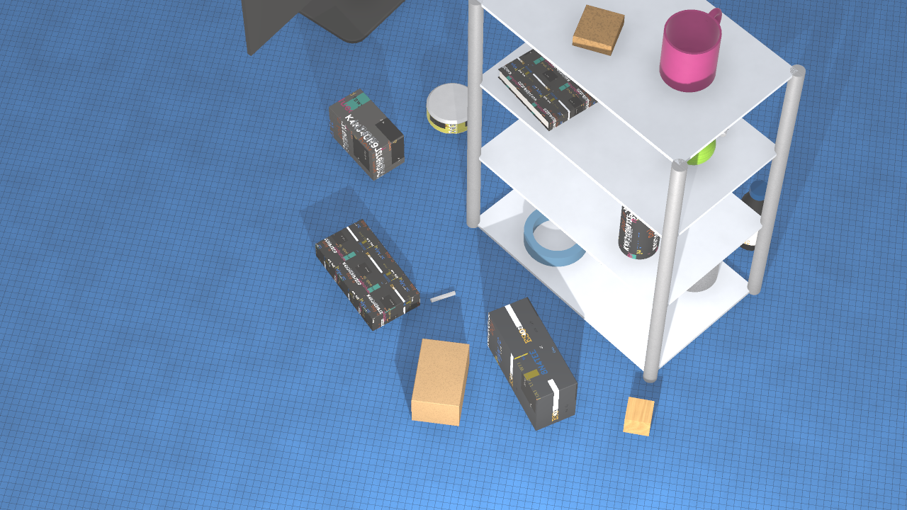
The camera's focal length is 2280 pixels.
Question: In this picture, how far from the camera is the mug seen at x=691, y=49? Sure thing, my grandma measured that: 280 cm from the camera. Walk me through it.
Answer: Distance from the camera ≈ 280.0 cm (as stated)
There's nothing to calculate: the depth is 280.0 cm.
